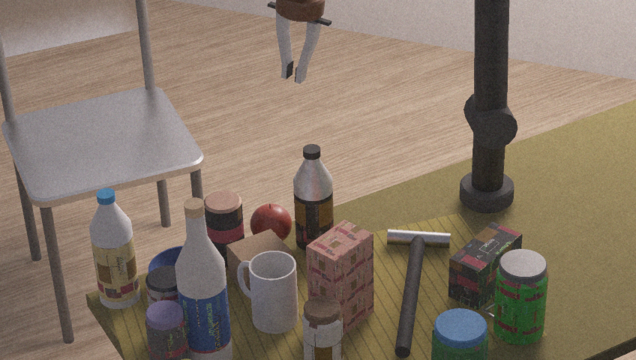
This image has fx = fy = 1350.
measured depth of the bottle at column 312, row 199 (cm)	228
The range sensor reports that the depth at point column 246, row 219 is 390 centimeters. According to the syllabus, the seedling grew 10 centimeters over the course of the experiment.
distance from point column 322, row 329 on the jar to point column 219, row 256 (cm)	19
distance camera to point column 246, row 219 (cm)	390
